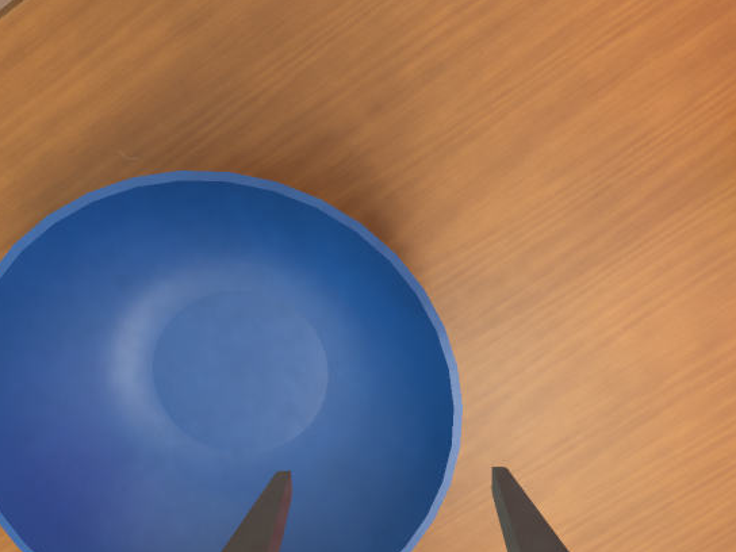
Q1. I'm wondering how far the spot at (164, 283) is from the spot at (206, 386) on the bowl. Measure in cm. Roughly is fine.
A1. 5 centimetres

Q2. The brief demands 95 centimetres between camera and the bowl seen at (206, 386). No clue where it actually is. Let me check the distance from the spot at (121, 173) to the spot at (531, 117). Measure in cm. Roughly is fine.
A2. 16 centimetres

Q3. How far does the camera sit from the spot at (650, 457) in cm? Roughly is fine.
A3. 25 centimetres

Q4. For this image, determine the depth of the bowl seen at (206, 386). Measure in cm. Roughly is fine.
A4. 24 centimetres

